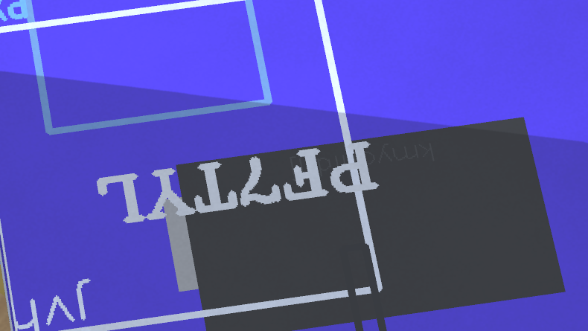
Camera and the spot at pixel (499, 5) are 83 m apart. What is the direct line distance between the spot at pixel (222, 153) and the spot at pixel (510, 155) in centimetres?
It's about 6.2 cm.

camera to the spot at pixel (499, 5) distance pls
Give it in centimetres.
About 83.1 cm, going by the photo. Is 83 m a typo?

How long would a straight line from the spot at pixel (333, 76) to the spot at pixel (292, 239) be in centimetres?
Around 4.2 cm.

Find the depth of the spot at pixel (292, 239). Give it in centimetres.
Approximately 80 cm.

